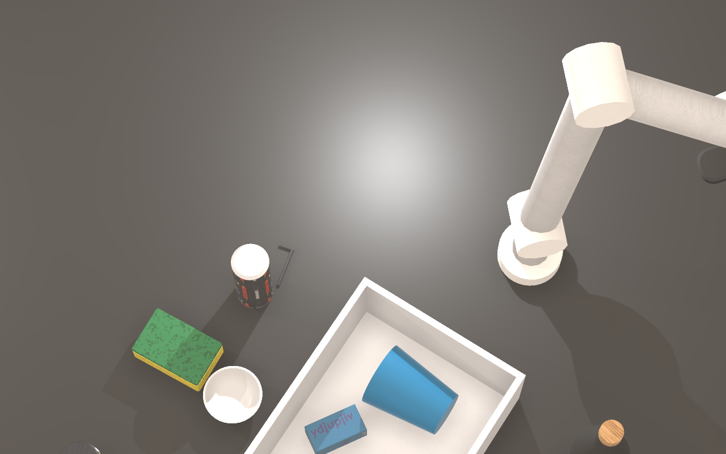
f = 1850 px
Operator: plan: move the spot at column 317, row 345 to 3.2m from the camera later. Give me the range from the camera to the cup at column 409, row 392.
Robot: Roughly 2.53m.
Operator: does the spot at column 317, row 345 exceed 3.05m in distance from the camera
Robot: No.
